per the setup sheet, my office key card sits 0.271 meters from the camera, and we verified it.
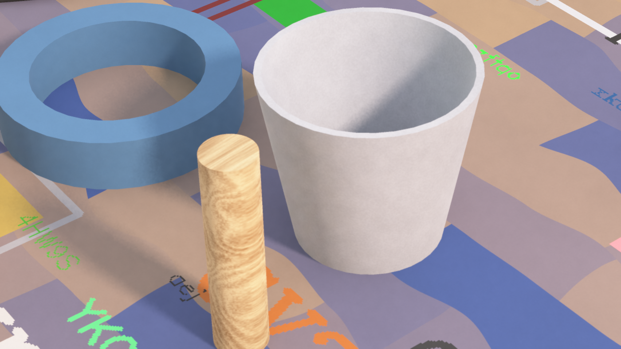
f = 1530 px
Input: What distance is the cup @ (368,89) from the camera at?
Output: Approximately 0.61 meters
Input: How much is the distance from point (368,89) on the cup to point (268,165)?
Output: Approximately 0.06 meters
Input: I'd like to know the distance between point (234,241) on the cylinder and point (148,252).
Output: Approximately 0.09 meters
